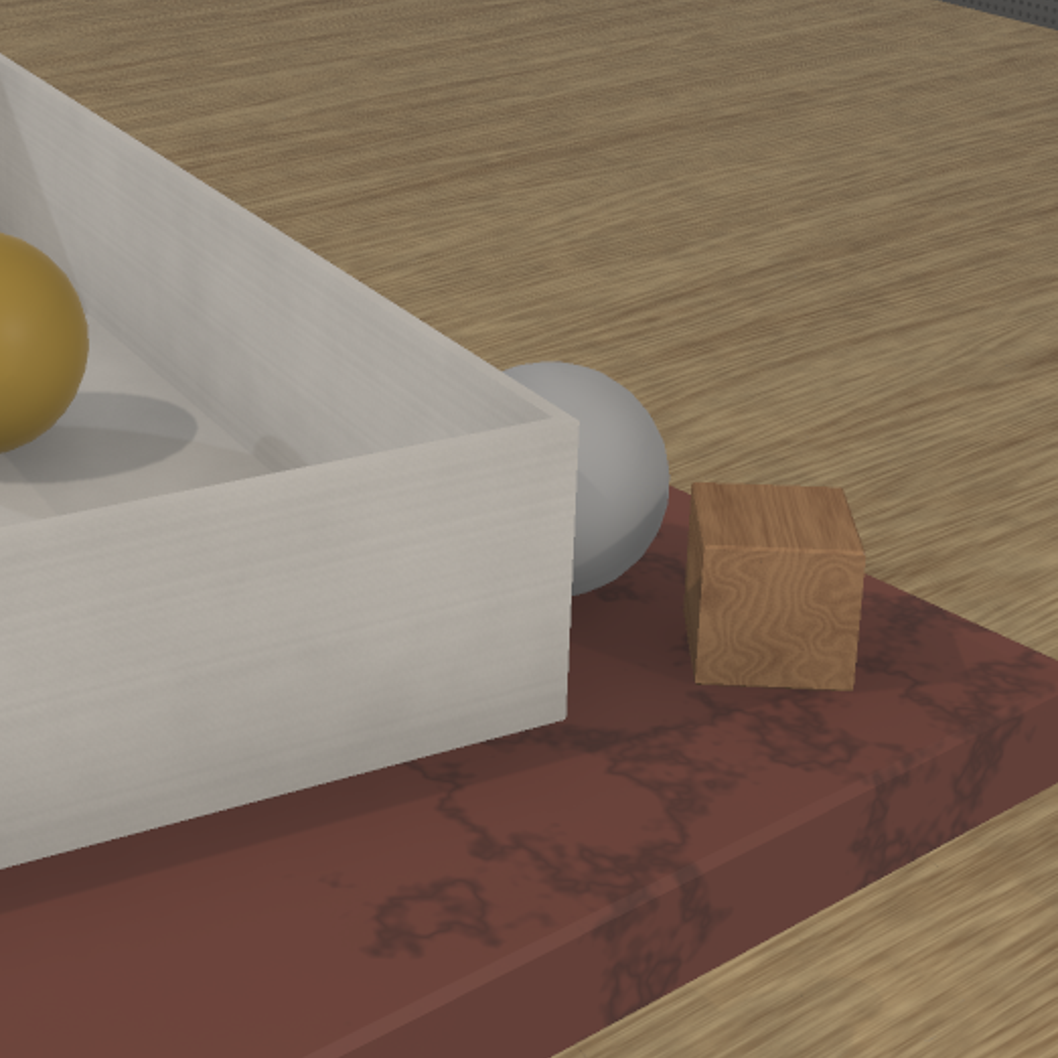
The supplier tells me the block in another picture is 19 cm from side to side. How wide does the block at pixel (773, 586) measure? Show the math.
Depth ≈ 51.6 cm
Opposite edges: (687, 582), (863, 590)
Size in the image = sqrt((863 - 687)^2 + (590 - 582)^2) = 176 px
Focal length ≈ 2180 px
Actual size = depth * size in the image / focal length = 51.6 * 176 / 2180 = 4.2 cm
